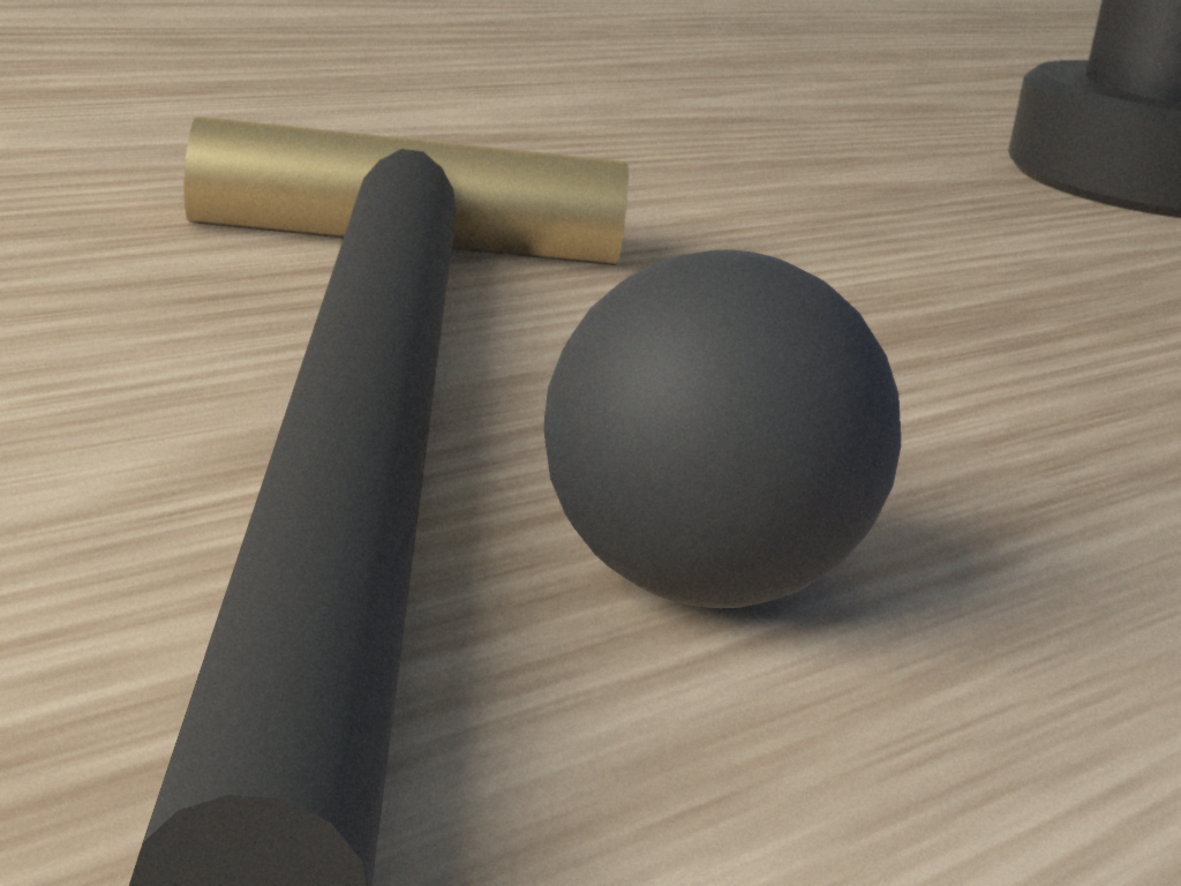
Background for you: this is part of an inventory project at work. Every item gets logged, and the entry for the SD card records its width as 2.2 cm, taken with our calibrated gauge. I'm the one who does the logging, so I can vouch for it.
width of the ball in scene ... 5 cm
